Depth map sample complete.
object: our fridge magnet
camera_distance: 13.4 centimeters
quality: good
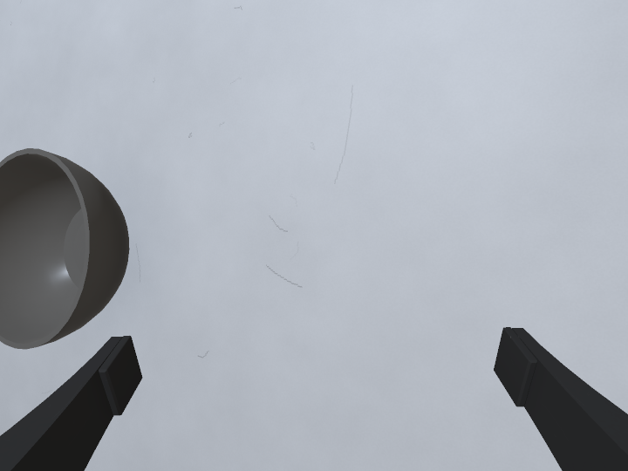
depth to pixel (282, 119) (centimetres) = 19.4
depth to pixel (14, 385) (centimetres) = 27.4
